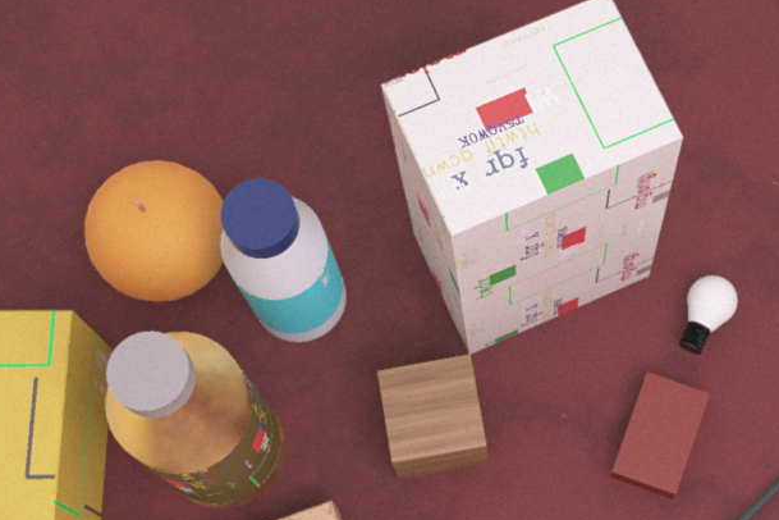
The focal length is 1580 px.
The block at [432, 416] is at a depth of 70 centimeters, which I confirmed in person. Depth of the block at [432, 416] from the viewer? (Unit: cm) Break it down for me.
Distance = 70.0 cm (as stated)
No estimate is needed, so the answer is 70.0 cm.
